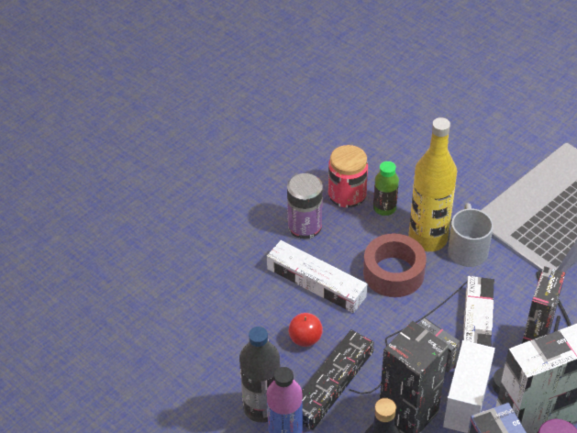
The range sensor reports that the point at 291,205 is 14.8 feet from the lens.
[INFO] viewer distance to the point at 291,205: 14.8 feet
